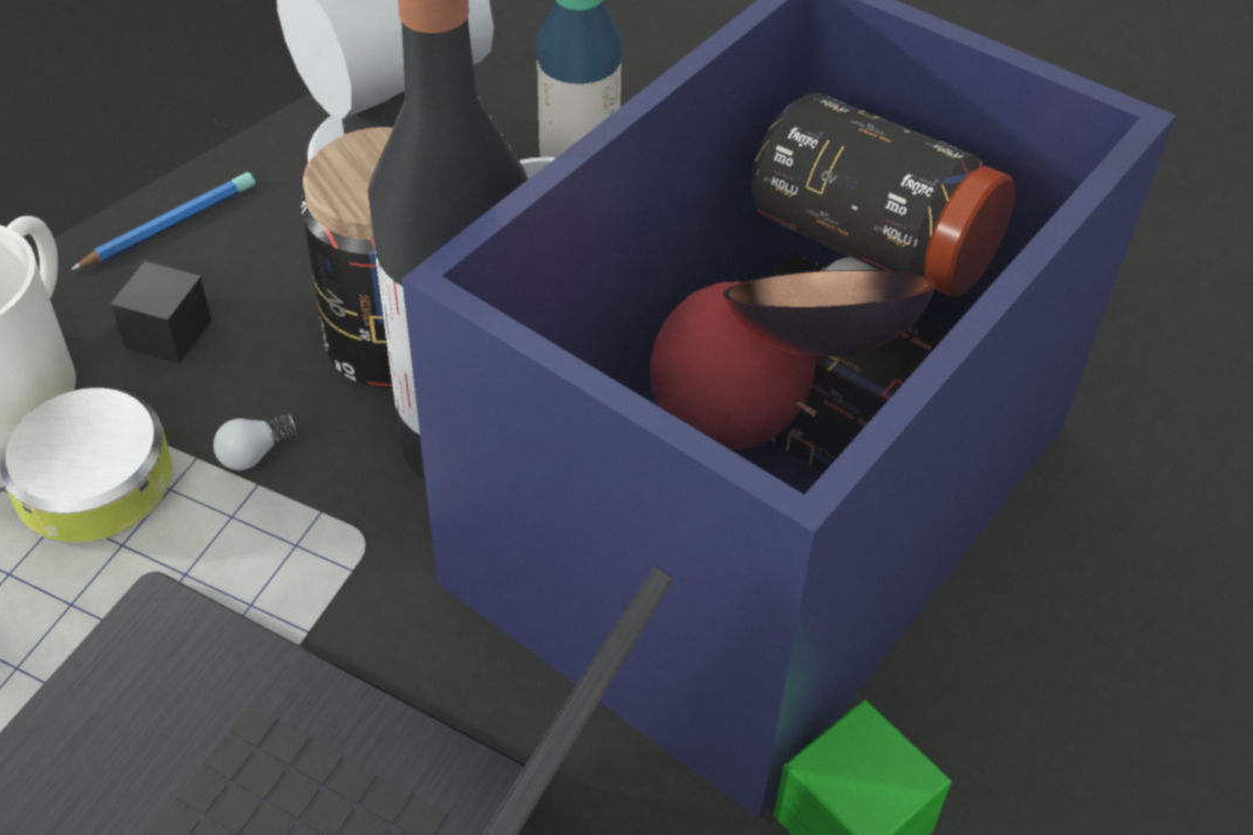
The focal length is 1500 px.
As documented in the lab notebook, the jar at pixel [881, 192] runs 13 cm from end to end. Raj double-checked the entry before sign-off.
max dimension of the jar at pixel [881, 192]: 13 cm.
